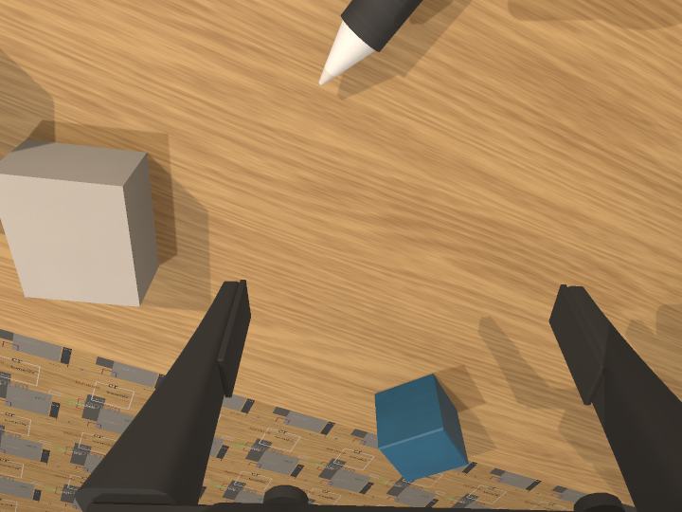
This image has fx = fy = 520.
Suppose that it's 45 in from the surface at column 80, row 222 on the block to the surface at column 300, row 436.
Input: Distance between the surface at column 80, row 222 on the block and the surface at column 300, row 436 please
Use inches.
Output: 45
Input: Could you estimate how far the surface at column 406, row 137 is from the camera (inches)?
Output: 6.4
